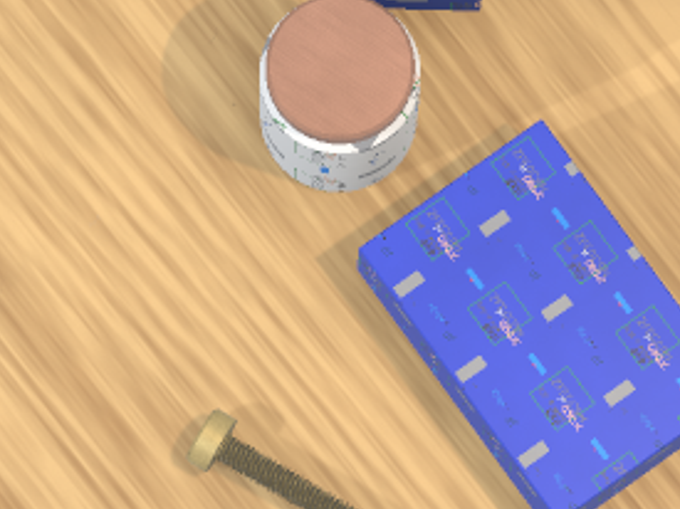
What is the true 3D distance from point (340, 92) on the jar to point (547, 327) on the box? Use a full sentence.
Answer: The 3D distance between point (340, 92) on the jar and point (547, 327) on the box comes to 0.16 metres.
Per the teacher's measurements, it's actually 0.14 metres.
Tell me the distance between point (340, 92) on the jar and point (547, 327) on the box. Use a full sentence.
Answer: Taking depth into account, point (340, 92) on the jar and point (547, 327) on the box are 0.14 metres apart.
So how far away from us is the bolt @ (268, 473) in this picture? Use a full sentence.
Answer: The range from the camera to the bolt @ (268, 473) is 2.8 metres.
